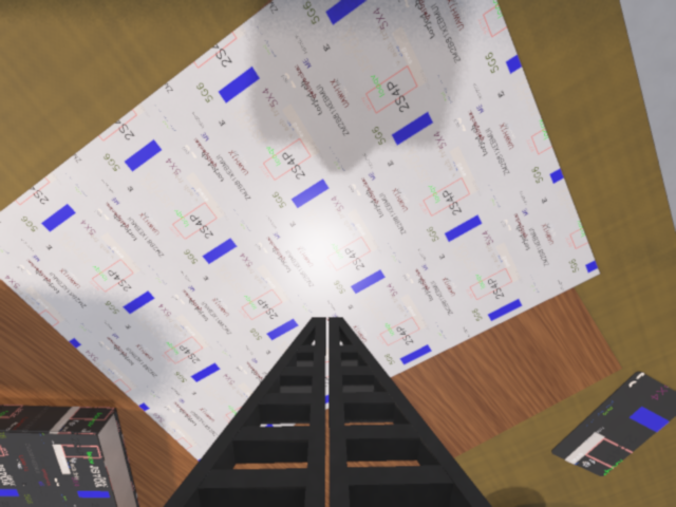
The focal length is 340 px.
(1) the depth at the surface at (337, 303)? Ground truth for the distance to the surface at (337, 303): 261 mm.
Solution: 261 mm.
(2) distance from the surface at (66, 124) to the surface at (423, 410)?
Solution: ~343 mm.
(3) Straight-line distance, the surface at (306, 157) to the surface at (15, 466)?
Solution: ~350 mm.
